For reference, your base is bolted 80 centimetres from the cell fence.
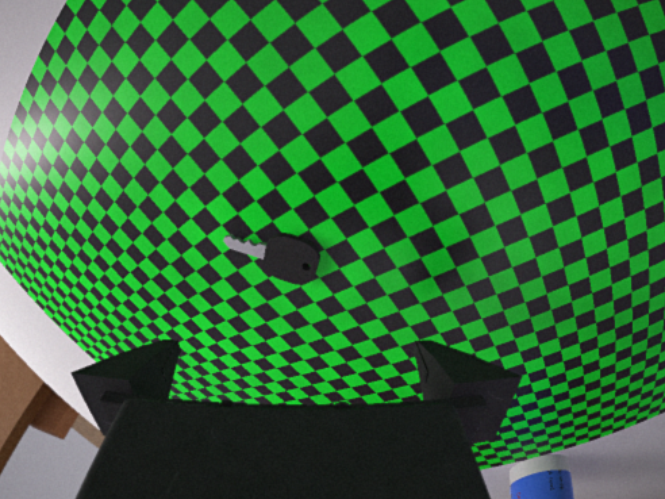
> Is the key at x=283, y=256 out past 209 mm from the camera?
no
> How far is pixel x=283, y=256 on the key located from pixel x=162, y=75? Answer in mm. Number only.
93
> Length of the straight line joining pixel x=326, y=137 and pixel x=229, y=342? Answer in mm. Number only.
138
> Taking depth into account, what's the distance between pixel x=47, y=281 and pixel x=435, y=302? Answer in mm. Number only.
279
